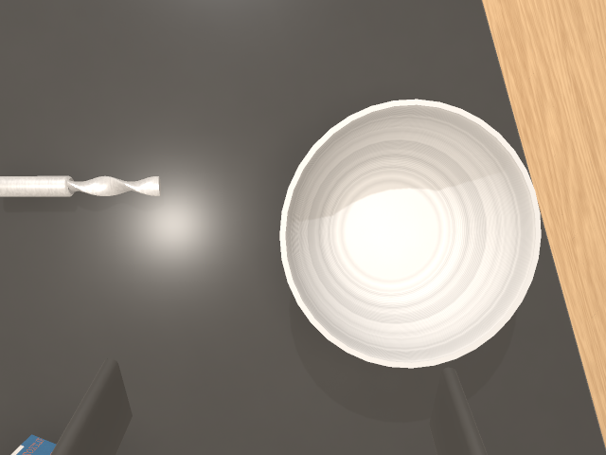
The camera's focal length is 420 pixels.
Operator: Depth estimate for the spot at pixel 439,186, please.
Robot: 267 mm
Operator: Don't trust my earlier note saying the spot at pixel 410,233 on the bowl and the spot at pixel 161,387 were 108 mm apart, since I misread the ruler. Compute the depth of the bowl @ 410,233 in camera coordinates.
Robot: 270 mm
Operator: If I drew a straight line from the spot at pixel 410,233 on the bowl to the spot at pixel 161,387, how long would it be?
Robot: 183 mm
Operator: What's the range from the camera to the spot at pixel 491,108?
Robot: 275 mm
